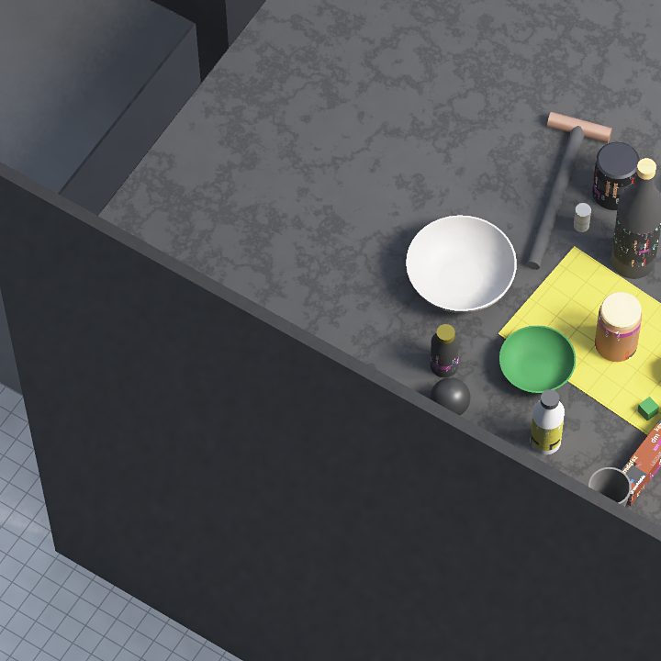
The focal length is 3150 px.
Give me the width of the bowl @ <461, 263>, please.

Around 0.6 feet

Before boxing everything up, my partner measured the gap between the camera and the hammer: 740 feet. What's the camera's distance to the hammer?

That 740 feet doesn't fit this picture. I'd estimate 17.7 feet.

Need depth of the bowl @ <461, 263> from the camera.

Around 17.5 feet

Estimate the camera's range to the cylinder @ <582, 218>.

Around 17.5 feet

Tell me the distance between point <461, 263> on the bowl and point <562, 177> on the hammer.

Around 0.8 feet

